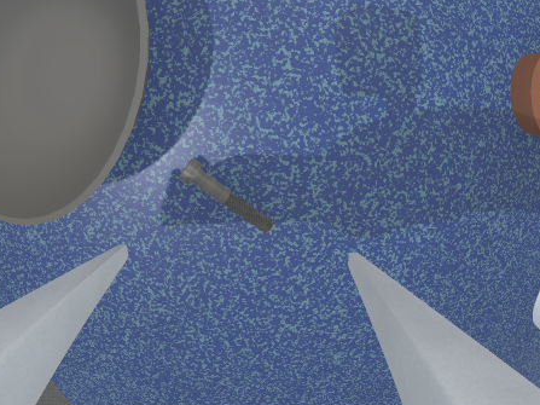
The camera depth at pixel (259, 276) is 17.8 cm.
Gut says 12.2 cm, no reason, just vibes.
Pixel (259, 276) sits 17.8 cm from the camera.
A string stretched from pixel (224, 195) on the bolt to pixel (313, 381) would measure 16 cm.
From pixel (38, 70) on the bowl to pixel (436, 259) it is 26.3 cm.
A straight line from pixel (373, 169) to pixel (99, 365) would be 24 cm long.
